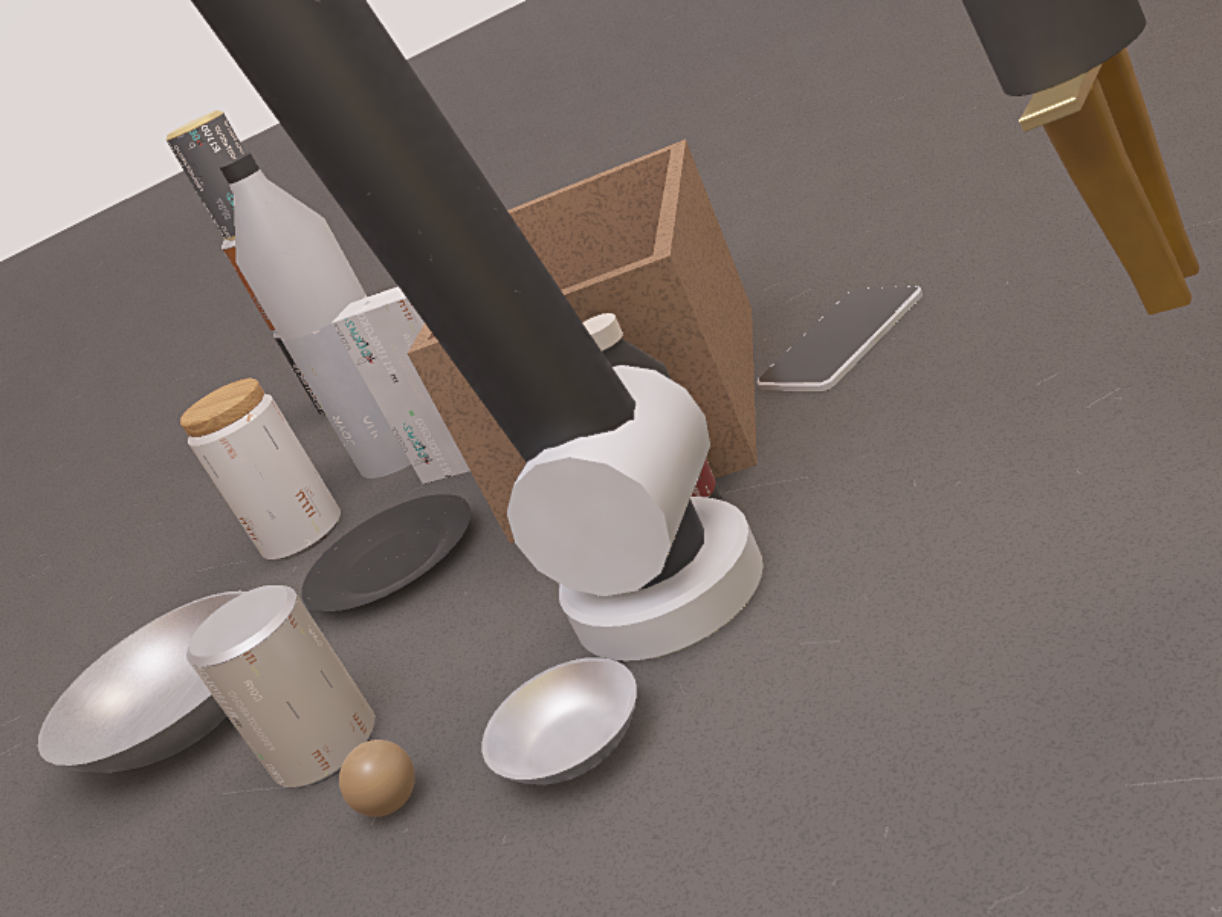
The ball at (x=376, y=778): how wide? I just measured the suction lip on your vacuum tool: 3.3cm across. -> Roughly 4cm
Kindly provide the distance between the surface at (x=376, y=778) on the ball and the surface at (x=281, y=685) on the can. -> Roughly 9.1cm
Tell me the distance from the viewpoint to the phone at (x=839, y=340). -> Roughly 96.2cm
